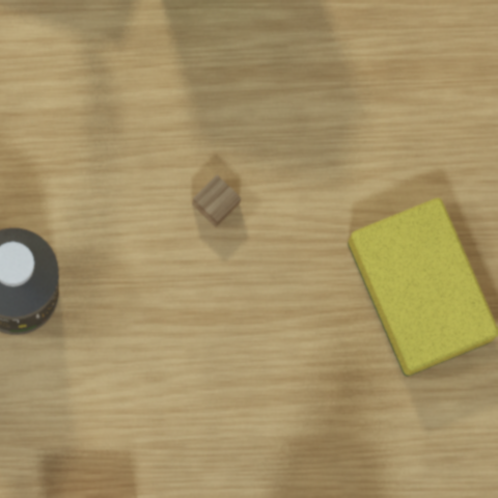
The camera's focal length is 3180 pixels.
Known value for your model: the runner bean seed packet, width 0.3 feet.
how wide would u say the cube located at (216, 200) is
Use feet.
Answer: 0.1
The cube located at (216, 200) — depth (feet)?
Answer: 7.9
